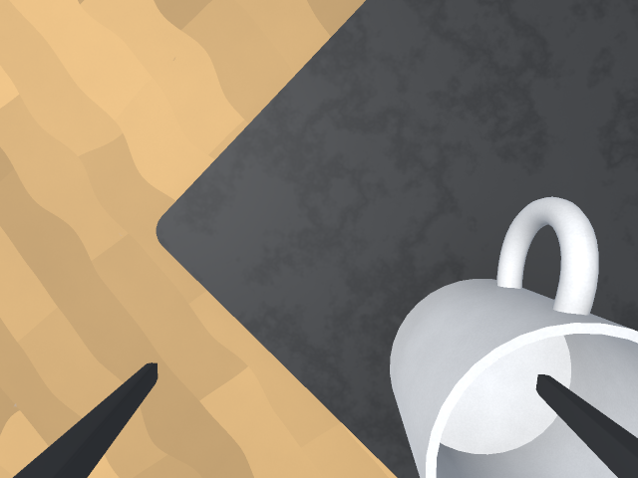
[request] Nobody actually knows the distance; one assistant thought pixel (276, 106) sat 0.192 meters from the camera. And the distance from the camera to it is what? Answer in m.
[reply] Roughly 0.201 meters
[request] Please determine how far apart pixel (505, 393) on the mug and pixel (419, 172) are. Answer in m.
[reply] Roughly 0.112 meters
